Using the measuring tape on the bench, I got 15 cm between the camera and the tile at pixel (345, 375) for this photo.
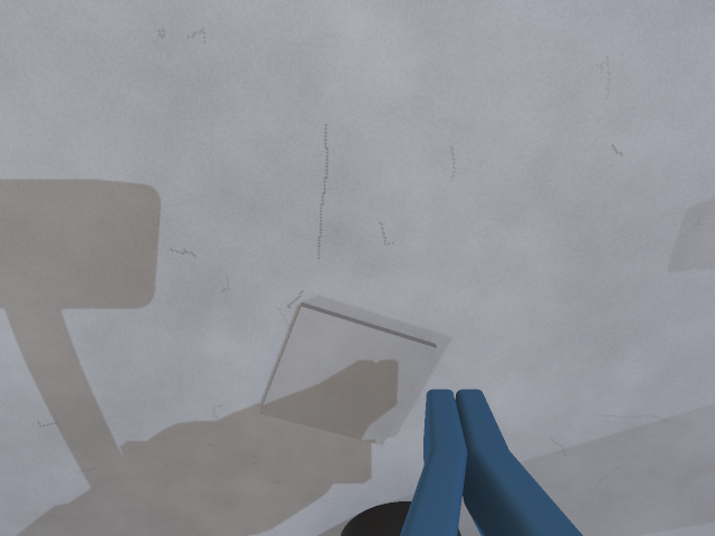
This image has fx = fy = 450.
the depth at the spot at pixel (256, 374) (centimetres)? 15.2 centimeters
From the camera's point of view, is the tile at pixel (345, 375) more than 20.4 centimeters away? No
